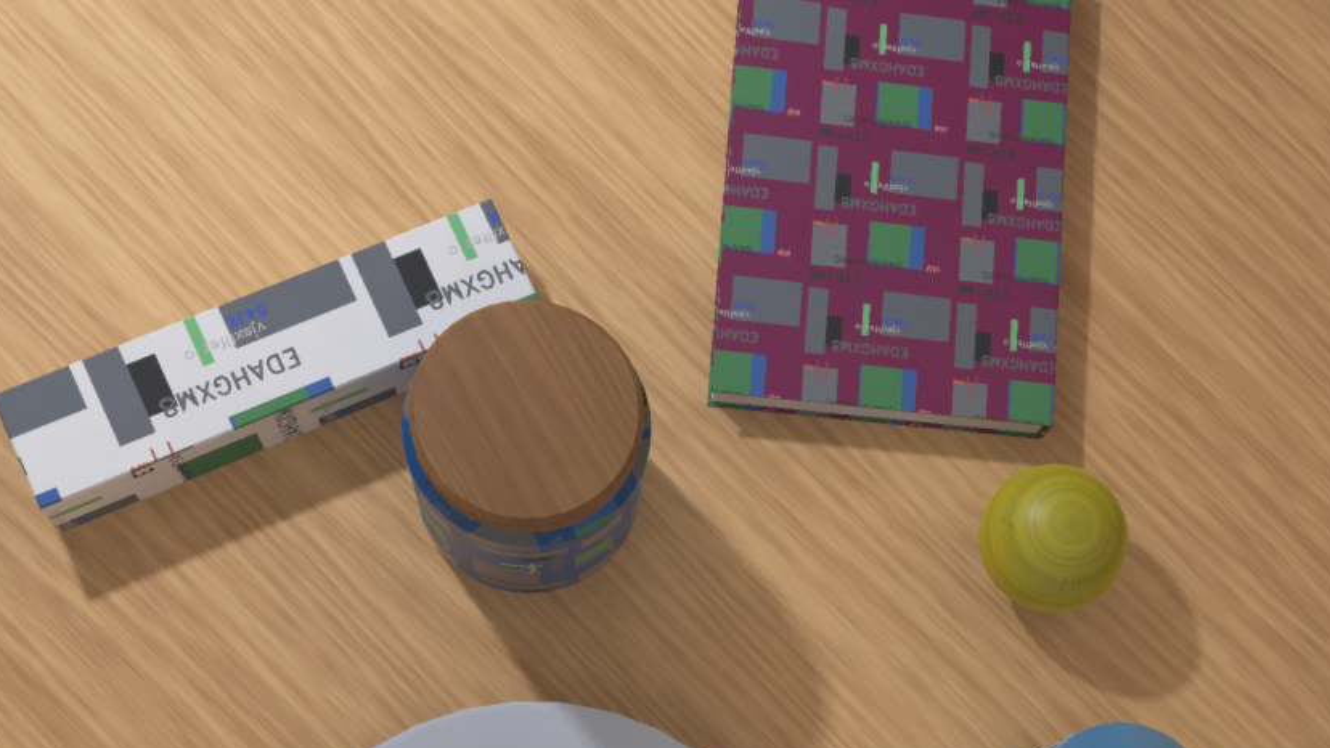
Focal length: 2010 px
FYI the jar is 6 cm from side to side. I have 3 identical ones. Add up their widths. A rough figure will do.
18 cm
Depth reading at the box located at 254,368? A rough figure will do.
approx. 53 cm
